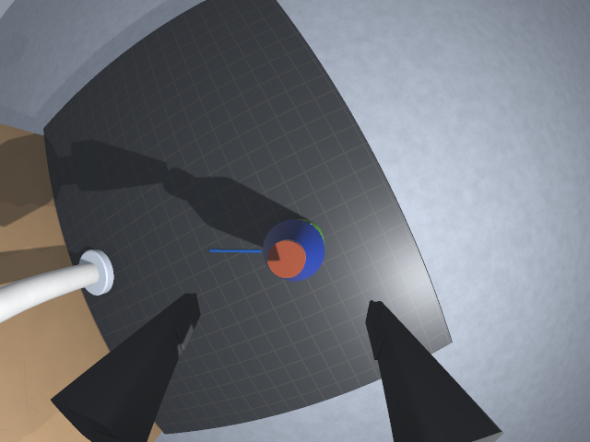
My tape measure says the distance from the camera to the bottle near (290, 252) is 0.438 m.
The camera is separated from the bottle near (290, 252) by 0.438 m.
